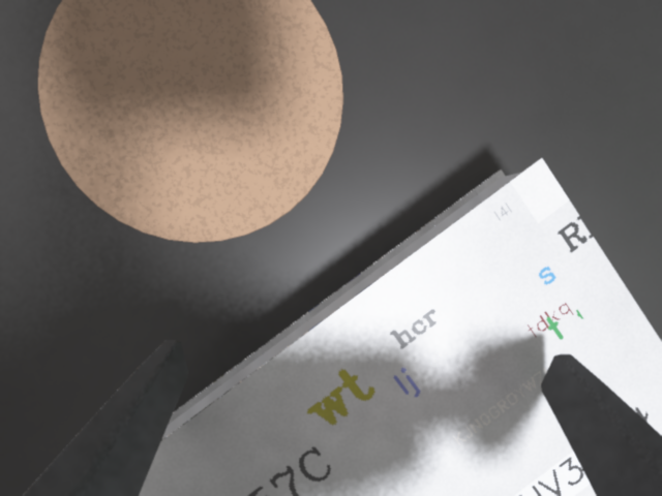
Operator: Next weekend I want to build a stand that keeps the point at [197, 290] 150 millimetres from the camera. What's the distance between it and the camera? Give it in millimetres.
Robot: 114 mm
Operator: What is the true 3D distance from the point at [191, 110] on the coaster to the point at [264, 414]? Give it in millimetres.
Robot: 90 mm
